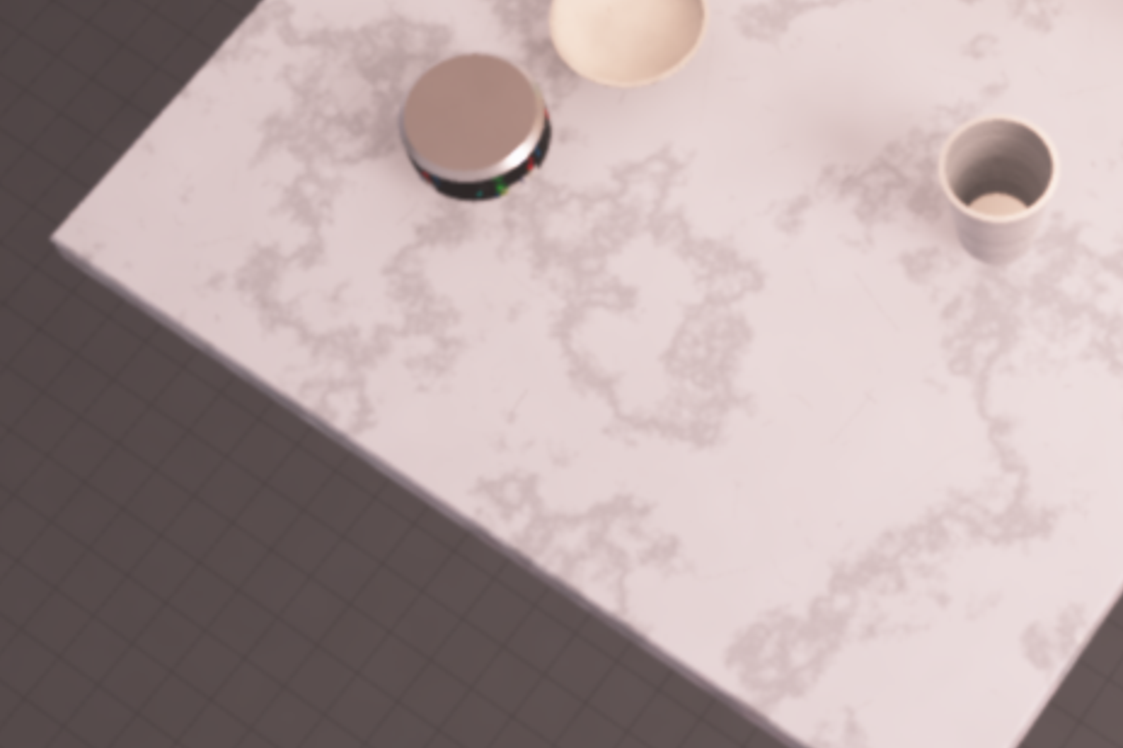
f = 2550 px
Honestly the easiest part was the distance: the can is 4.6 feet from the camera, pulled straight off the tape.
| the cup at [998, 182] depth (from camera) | 4.6 feet |
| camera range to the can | 4.6 feet |
